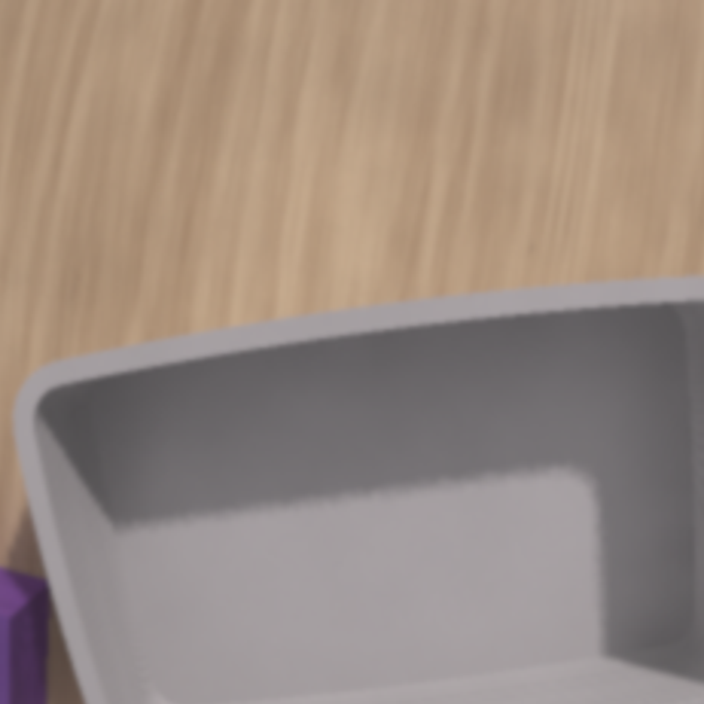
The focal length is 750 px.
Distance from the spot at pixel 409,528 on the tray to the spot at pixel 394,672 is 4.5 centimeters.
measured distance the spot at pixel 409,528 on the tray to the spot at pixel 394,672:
4.5 centimeters
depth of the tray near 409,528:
20.2 centimeters
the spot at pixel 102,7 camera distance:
20.2 centimeters
